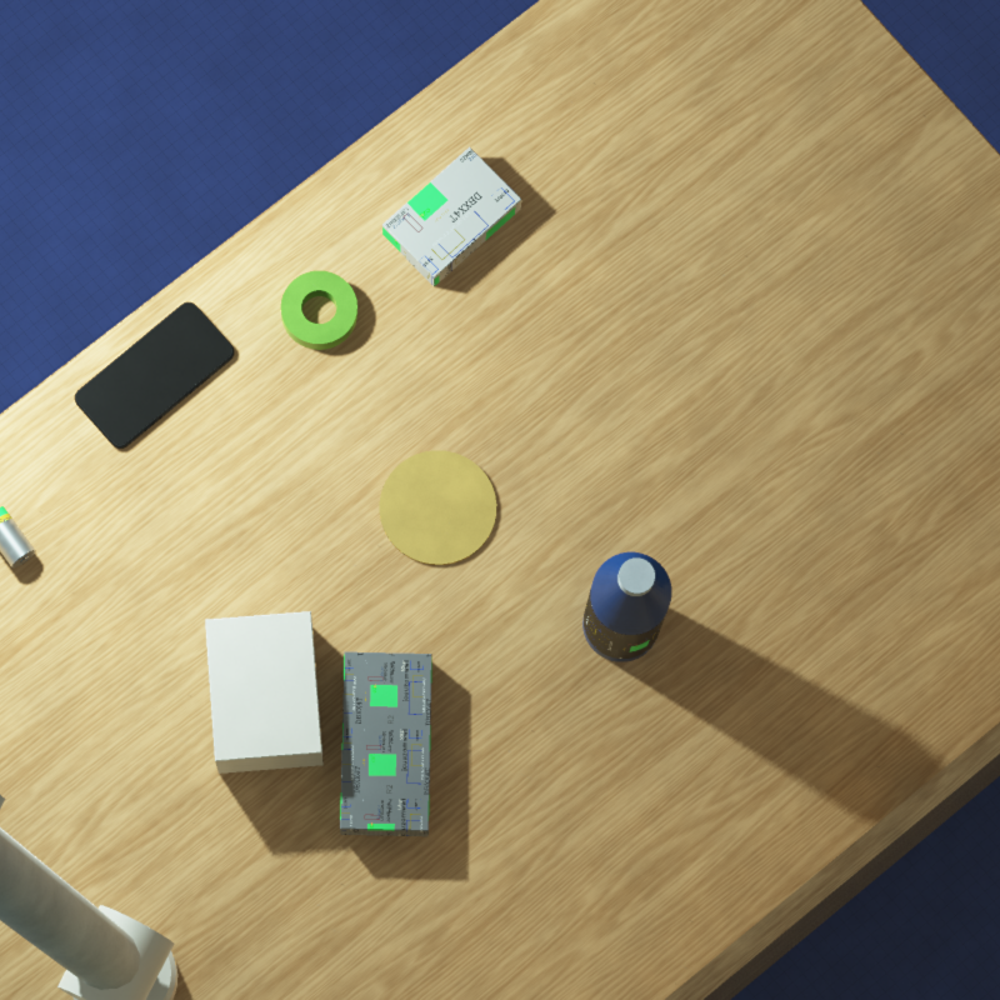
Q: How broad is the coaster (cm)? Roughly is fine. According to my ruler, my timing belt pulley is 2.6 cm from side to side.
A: 10 cm
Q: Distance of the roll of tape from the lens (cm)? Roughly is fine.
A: 313 cm
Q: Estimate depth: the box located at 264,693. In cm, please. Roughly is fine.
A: 300 cm
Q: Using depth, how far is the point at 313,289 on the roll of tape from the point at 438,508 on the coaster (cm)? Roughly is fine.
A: 23 cm
